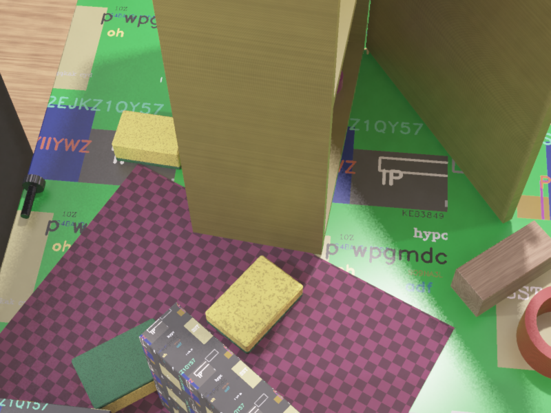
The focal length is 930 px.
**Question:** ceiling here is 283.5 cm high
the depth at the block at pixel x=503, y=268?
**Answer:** 110.9 cm

